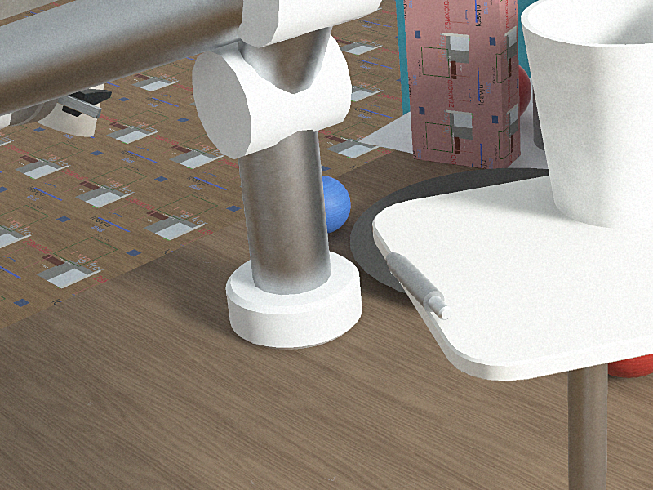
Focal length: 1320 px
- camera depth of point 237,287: 37.3 inches
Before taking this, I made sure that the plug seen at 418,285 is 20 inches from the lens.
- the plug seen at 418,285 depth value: 20 inches
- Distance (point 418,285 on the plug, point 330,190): 23.3 inches
